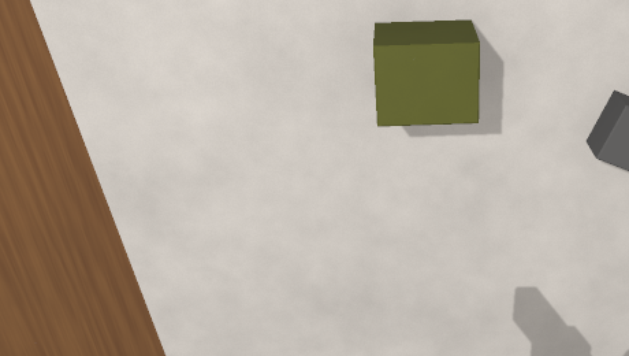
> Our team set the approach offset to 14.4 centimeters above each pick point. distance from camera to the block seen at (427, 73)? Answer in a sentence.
Along the camera's viewing axis, the block seen at (427, 73) is 38.2 centimeters out.
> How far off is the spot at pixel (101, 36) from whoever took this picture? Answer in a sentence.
The spot at pixel (101, 36) has a depth from the camera of 44.3 centimeters.
